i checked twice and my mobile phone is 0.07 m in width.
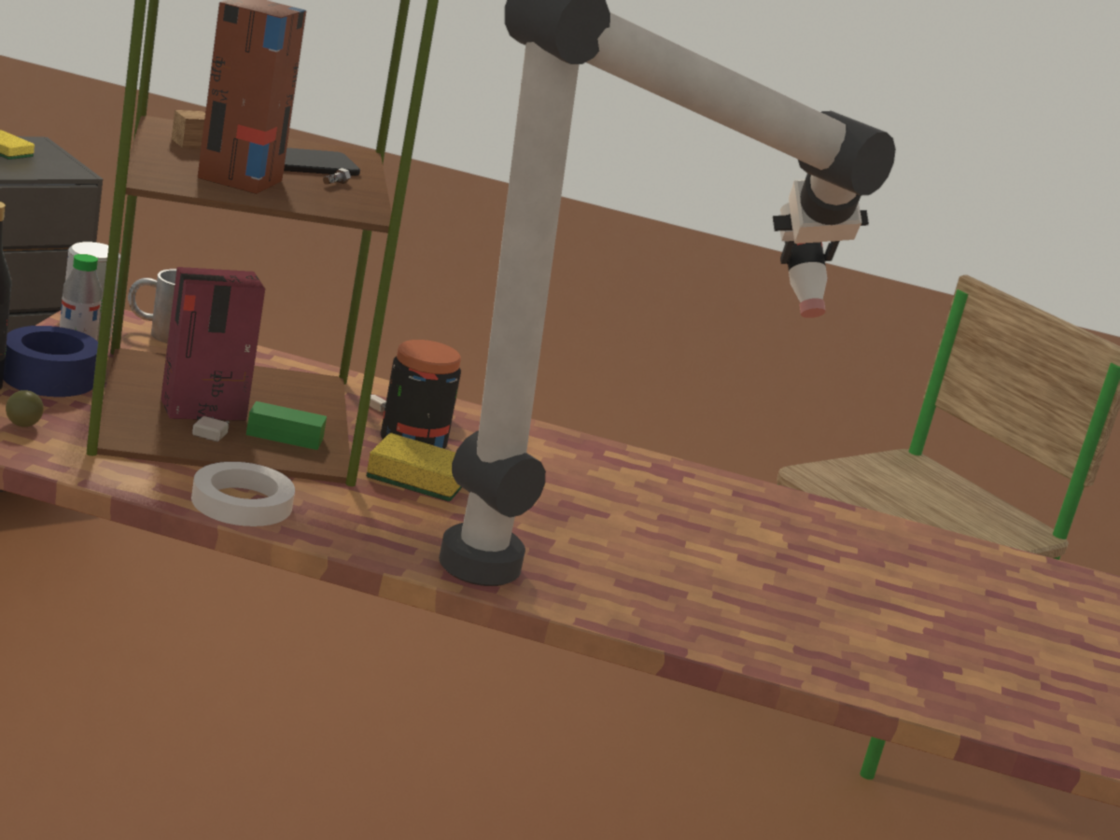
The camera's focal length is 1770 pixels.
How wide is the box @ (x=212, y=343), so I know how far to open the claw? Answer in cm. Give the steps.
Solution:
Distance from the camera ≈ 215.0 cm
Edge pixels: (168, 339), (255, 350)
Size in pixels = sqrt((255 - 168)^2 + (350 - 339)^2) = 88 px
Actual size = distance from the camera * size in pixels / focal length = 215.0 * 88 / 1770 = 10.7 cm
